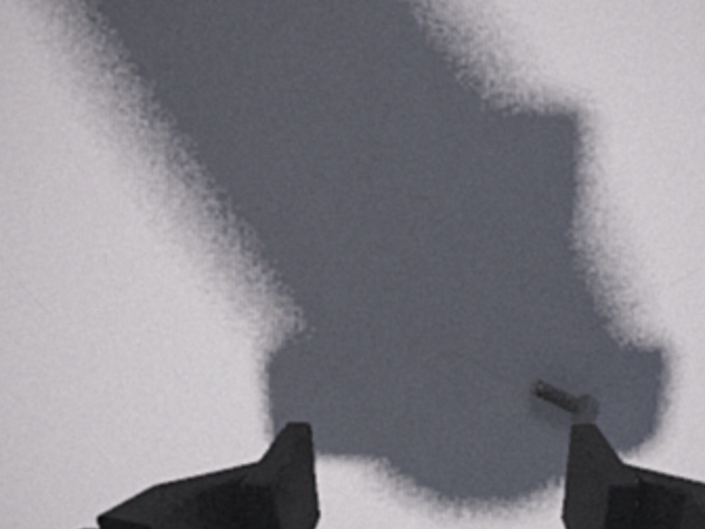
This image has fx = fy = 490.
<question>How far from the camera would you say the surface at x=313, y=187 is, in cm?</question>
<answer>approx. 14 centimetres</answer>
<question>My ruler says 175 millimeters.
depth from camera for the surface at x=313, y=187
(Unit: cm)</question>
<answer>17.5 centimetres</answer>
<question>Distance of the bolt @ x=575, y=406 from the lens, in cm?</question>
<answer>approx. 15.6 centimetres</answer>
